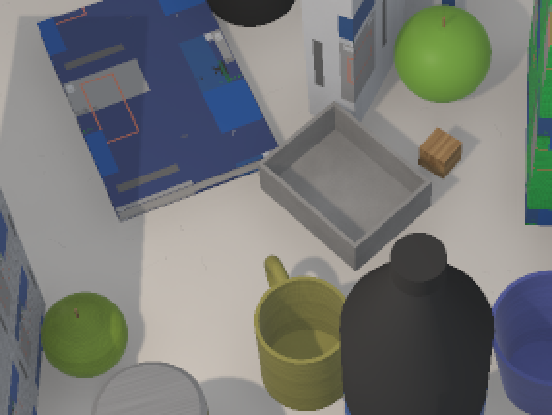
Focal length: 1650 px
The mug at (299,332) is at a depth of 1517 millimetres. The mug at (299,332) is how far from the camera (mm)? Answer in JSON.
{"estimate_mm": 1517}
